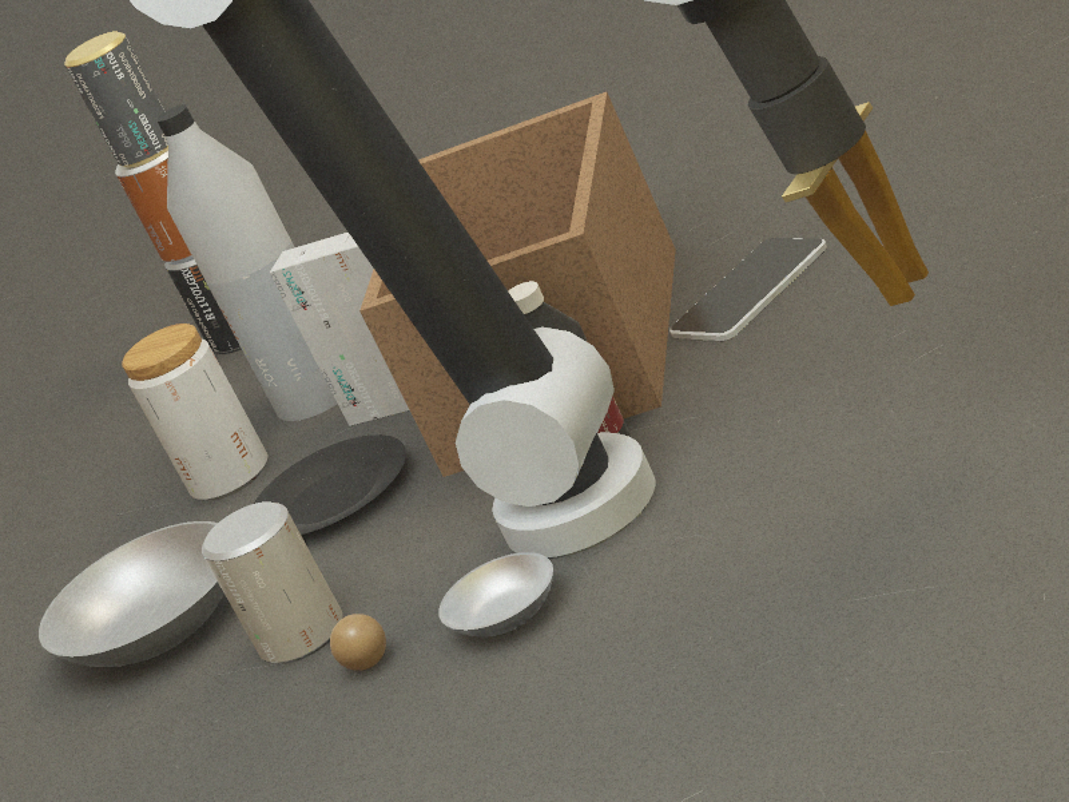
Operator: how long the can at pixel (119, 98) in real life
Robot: about 0.13 meters
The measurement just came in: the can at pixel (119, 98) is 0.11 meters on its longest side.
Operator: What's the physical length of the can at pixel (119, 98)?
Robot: 0.11 meters
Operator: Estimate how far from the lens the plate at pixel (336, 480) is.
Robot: about 1.83 meters
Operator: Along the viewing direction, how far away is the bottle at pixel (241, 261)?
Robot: about 1.89 meters
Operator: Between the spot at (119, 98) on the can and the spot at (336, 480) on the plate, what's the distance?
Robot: about 0.42 meters
